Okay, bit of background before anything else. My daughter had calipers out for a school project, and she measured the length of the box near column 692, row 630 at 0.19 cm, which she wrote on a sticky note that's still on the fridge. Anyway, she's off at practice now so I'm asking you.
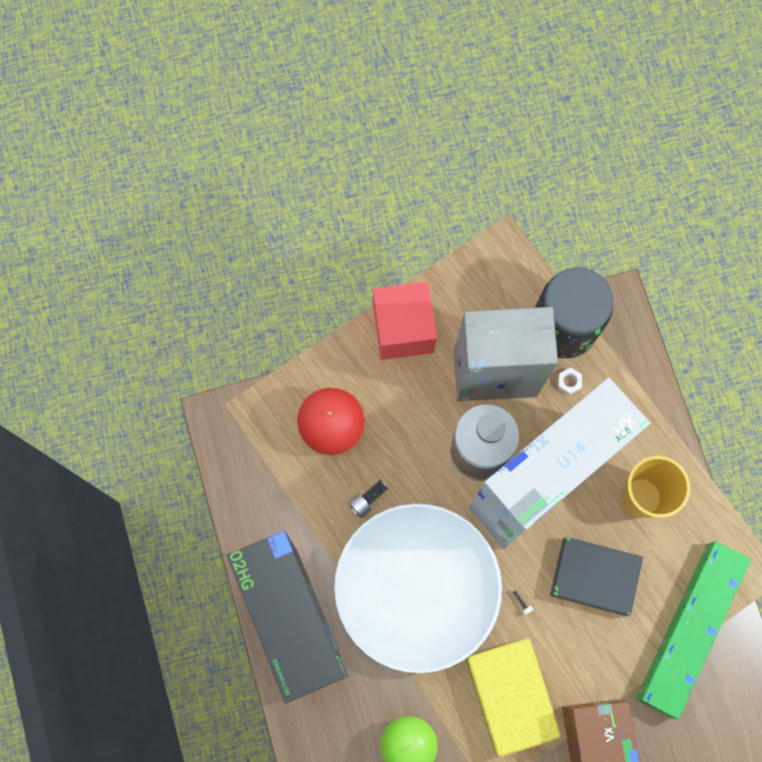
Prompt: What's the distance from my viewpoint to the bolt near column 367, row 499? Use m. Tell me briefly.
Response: I'd say 1.4 meters.

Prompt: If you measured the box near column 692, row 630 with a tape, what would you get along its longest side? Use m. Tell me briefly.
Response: That 0.19 cm doesn't fit this picture. I'd estimate 0.19 meters.

